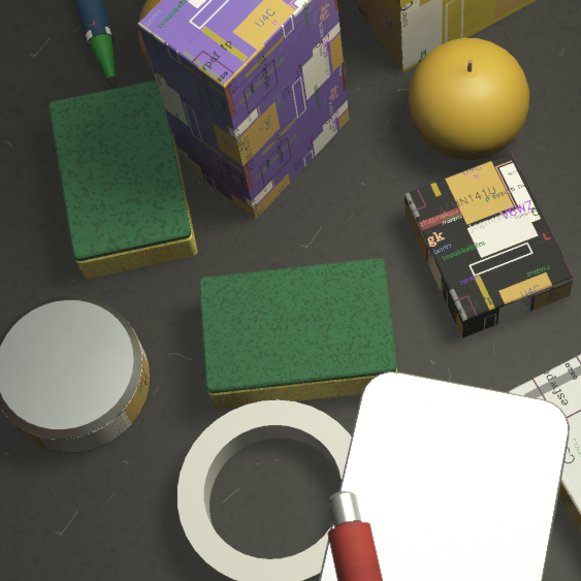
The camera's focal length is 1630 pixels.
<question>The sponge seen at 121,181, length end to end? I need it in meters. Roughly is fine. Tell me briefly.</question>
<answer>I make the sponge seen at 121,181 about 0.11 m.</answer>
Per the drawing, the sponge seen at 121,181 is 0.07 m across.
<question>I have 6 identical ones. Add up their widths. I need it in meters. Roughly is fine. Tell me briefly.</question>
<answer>That comes to 0.42 m.</answer>
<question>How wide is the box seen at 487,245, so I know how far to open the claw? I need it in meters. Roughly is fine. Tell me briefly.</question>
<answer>0.07 m</answer>
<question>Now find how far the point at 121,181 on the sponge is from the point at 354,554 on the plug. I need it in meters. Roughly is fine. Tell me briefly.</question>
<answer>Straight line: 0.42 m.</answer>
